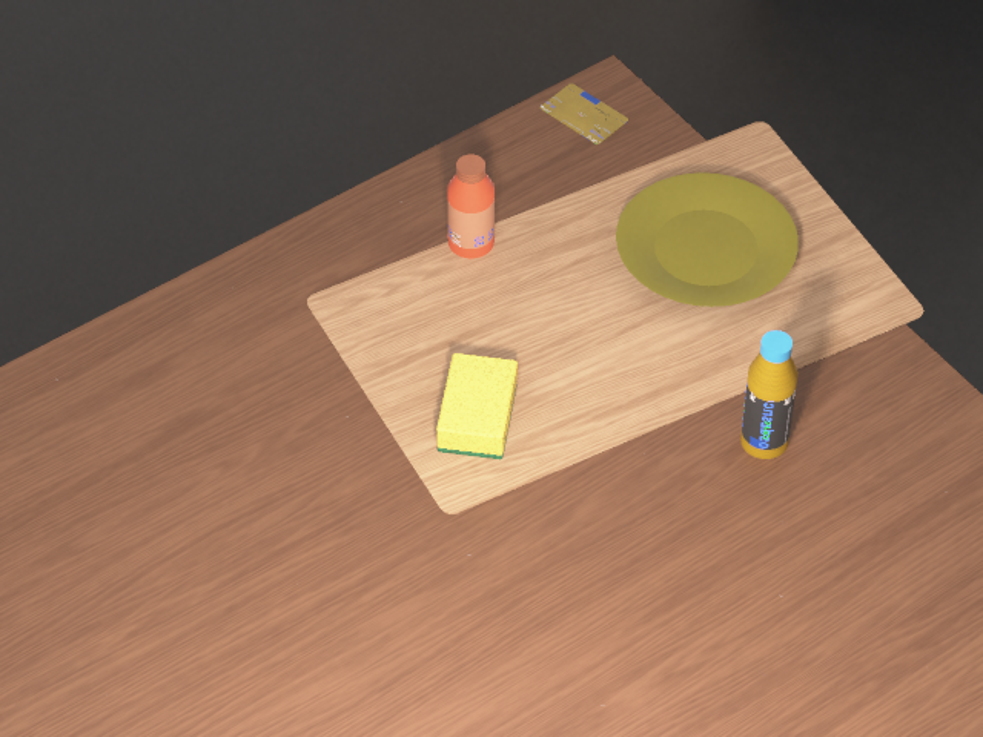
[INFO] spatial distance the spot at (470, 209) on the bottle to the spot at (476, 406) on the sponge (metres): 0.23
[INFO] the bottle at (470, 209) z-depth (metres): 2.84
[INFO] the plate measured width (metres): 0.19
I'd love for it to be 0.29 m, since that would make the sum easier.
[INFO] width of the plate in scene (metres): 0.19
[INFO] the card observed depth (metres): 3.04
